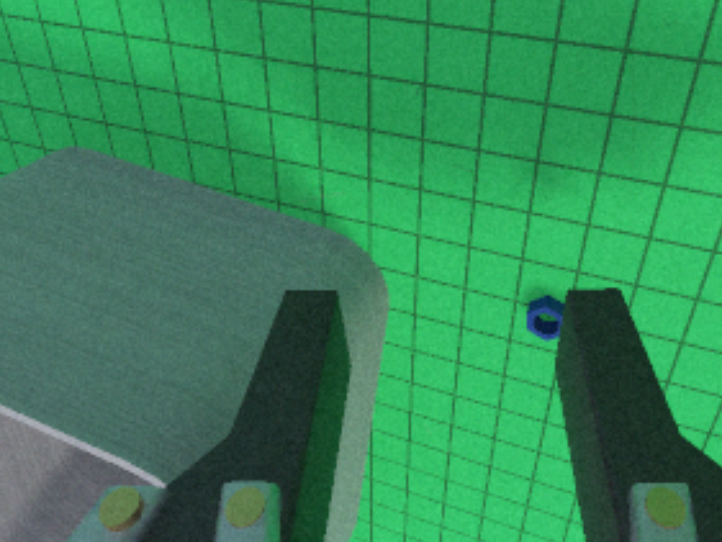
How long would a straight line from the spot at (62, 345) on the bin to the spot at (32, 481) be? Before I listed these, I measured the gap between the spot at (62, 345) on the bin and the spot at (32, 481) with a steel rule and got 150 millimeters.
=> 150 millimeters.
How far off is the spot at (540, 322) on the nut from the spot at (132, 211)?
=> 109 millimeters.
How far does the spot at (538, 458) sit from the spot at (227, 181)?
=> 122 millimeters.
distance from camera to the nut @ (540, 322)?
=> 148 millimeters.
